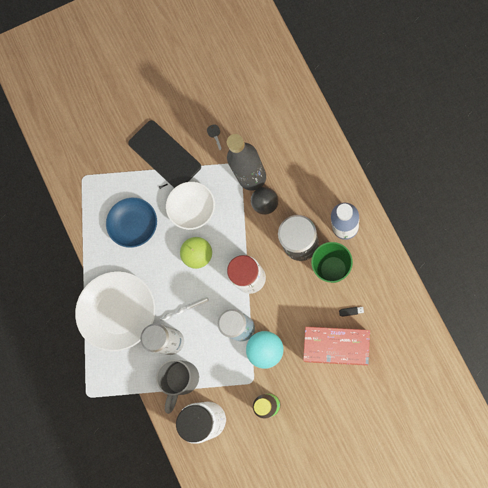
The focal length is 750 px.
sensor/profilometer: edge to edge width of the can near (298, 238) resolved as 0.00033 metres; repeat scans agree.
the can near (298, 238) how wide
I think there's been a mix-up: it looks like 0.07 metres, not 0.00033 metres.
